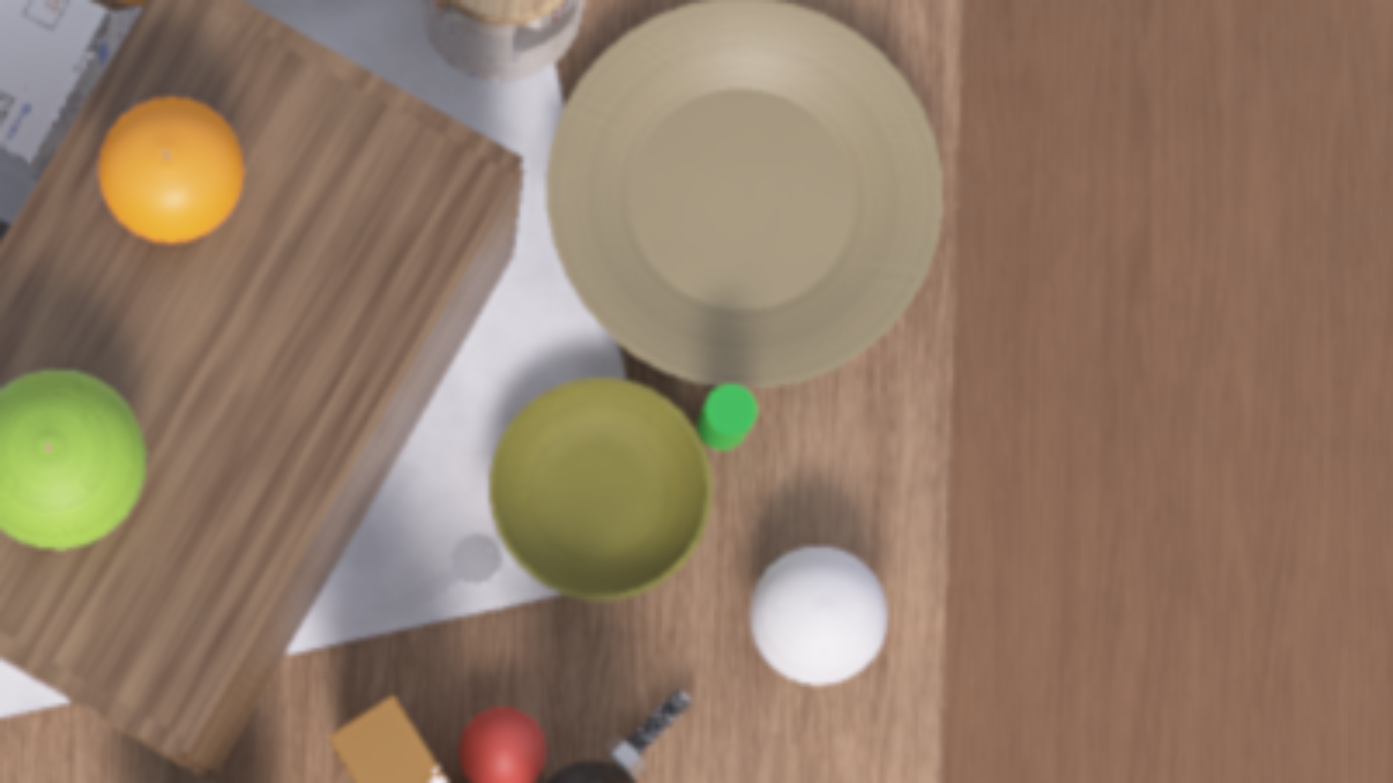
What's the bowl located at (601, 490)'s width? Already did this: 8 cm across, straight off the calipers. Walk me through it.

Real size = 8.0 cm (as stated)
Answer: 8.0 cm
